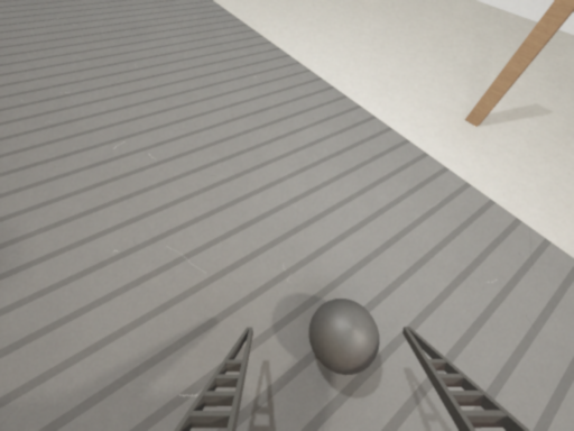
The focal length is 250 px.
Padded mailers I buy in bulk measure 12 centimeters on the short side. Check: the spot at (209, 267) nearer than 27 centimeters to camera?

Yes

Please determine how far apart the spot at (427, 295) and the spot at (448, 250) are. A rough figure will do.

5 centimeters

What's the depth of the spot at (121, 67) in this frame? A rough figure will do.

35 centimeters

